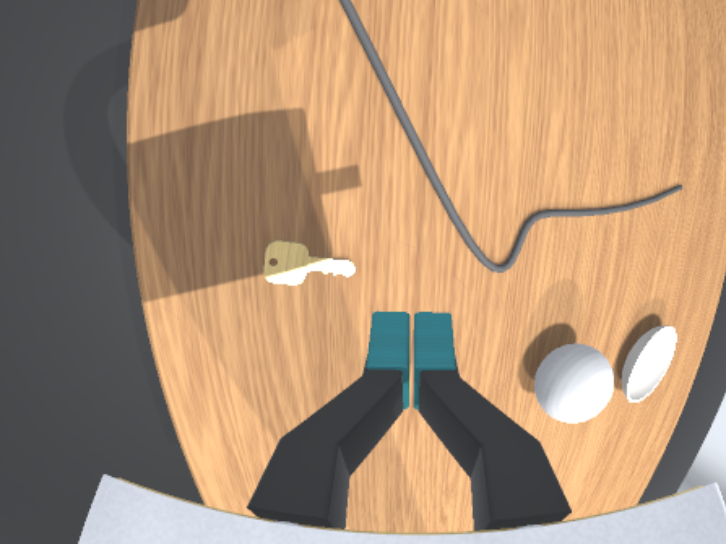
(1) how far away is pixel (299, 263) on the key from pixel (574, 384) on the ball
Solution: 17.9 cm
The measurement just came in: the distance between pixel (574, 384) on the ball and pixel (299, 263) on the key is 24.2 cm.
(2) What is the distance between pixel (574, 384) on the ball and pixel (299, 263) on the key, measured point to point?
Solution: 24.2 cm
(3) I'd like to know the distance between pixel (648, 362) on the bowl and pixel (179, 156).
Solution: 57.3 cm
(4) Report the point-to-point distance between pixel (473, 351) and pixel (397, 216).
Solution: 13.8 cm
